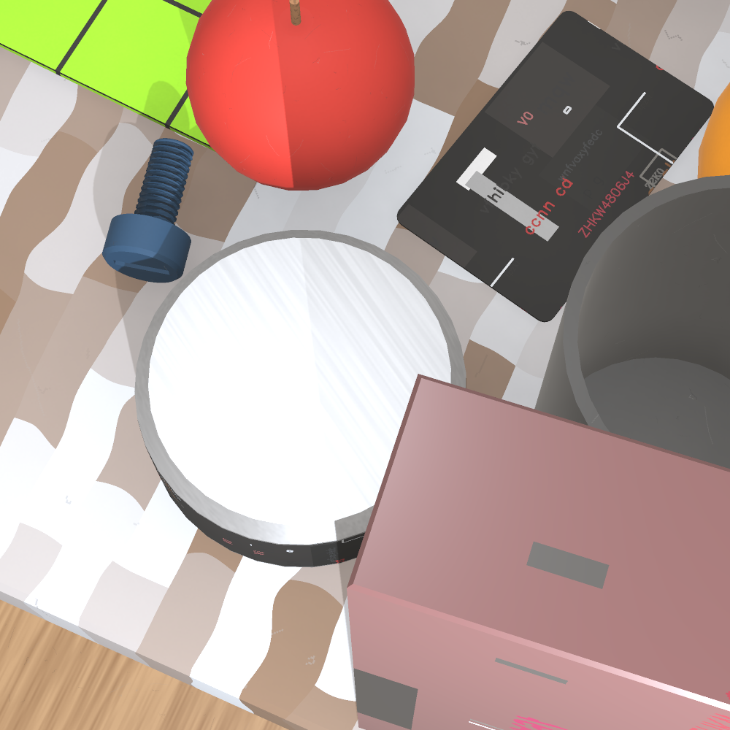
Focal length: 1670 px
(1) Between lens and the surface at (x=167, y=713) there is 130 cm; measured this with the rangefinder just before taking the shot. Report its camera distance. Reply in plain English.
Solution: The depth is 130 cm.
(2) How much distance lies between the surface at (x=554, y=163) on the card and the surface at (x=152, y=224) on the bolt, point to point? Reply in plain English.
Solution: It comes to 11.3 cm.
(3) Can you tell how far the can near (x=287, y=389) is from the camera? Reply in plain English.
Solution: It's 40.9 cm away.
